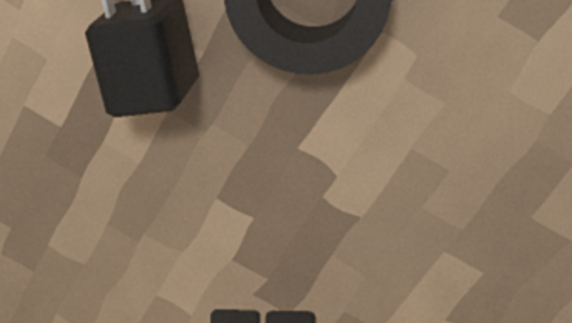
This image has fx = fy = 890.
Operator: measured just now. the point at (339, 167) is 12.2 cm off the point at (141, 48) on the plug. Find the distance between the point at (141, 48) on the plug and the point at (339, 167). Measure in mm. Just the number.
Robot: 122
